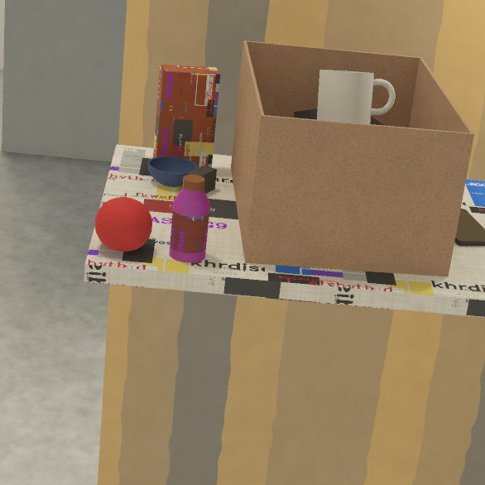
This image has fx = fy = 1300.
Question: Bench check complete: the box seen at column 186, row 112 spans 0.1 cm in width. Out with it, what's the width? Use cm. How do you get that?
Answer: 0.1 cm can't be right, so I'll go by the picture.
Depth ≈ 211.1 cm
Edge pixels: (157, 113), (215, 118)
Apparent size = √((215 - 157)² + (118 - 113)²) = 58 px
Physical size = depth · apparent size / focal length = 211.1 · 58 / 1300 = 9.4 cm
